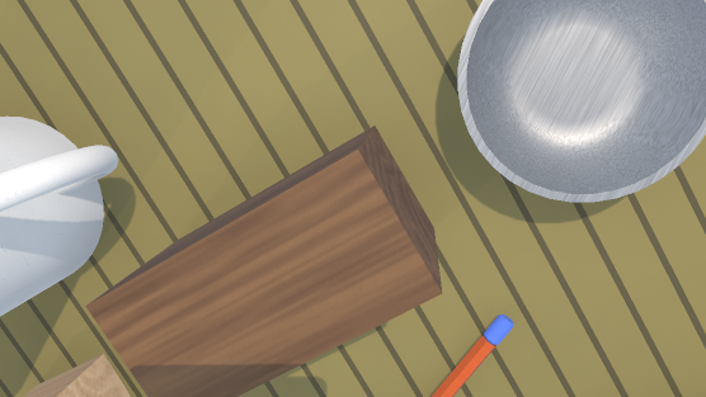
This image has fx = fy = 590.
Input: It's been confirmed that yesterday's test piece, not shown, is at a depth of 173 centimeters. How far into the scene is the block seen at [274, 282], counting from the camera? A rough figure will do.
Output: 17 centimeters.
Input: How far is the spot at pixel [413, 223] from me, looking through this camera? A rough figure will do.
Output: 19 centimeters.
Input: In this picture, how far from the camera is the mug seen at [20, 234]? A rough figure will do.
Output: 20 centimeters.
